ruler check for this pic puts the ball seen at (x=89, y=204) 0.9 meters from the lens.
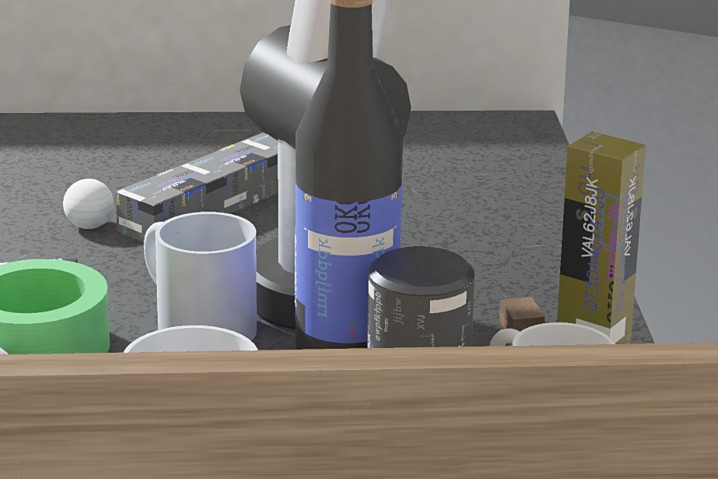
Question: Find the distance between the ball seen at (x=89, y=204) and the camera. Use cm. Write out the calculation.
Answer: Depth: about 90.0 cm (given)
There's nothing to calculate: the depth is 90.0 cm.
